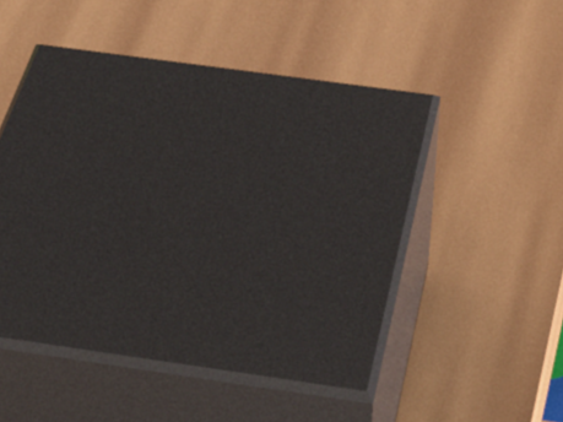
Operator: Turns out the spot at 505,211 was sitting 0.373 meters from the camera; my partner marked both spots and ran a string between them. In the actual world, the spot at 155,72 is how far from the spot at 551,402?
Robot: 0.756 meters
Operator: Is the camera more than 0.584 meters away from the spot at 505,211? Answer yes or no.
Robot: No
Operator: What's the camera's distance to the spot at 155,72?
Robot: 0.342 meters
